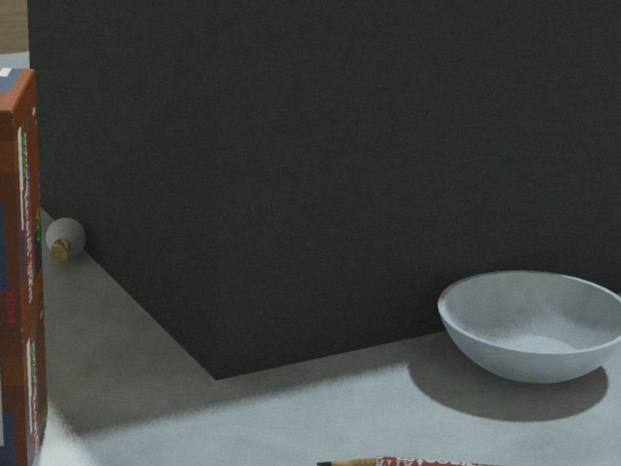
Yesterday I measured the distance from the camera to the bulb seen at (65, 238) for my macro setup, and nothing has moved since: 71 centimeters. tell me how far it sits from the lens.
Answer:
Relative to the camera, the bulb seen at (65, 238) sits at a depth of 71 centimeters.
